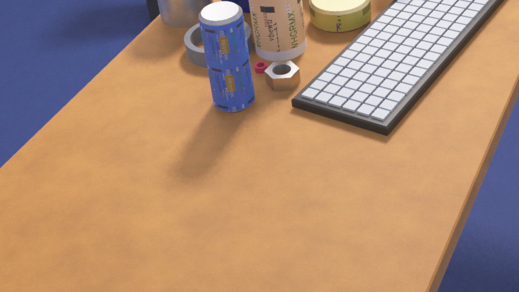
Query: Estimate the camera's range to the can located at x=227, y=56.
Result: 107.9cm
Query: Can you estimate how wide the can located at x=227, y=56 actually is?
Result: 5.2cm
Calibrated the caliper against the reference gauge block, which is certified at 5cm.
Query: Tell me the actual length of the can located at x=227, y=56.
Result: 14cm
